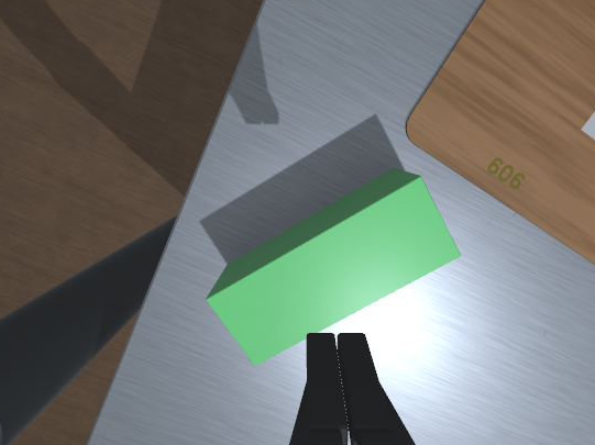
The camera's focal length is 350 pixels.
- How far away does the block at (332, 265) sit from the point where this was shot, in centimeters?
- 18.8 cm
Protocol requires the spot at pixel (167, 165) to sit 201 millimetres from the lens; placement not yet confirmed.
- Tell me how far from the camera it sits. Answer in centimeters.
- 107.6 cm
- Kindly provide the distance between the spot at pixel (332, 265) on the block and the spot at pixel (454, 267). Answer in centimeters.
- 11.1 cm
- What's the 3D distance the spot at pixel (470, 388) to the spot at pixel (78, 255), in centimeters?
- 121 cm
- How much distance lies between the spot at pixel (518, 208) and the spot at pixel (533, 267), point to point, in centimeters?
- 4.8 cm
